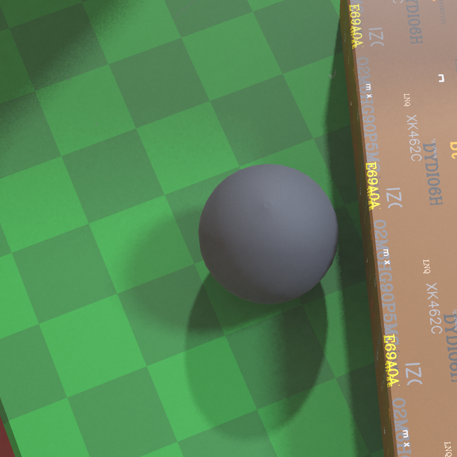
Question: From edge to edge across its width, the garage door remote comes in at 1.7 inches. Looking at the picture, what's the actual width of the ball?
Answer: It's about 1.6 inches across.

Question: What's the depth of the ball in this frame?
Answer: Around 18.7 inches.

